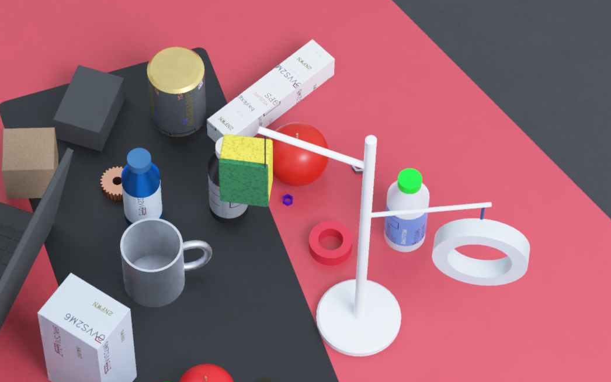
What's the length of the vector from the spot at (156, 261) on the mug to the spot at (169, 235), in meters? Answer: 0.06
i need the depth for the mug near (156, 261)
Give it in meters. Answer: 3.1
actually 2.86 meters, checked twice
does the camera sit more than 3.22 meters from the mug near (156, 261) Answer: no
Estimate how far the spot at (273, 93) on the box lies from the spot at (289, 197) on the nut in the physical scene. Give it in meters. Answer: 0.13
